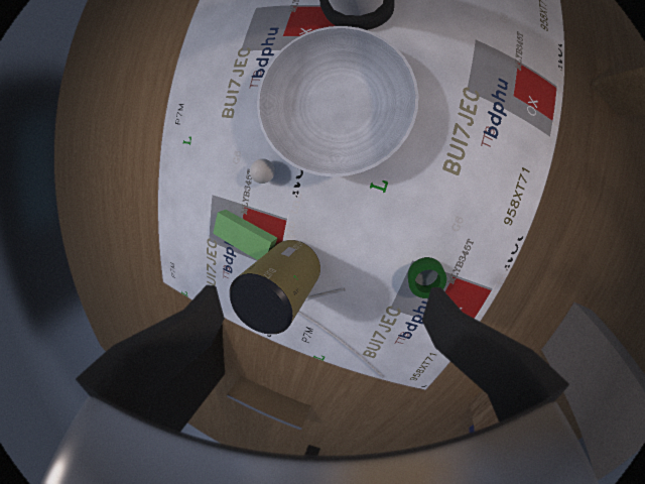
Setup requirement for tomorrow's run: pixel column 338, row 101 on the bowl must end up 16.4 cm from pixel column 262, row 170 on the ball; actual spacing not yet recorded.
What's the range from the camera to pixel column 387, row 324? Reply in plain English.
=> The depth is 31.8 cm.
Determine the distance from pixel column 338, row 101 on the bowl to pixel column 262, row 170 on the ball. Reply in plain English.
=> Around 11.9 cm.
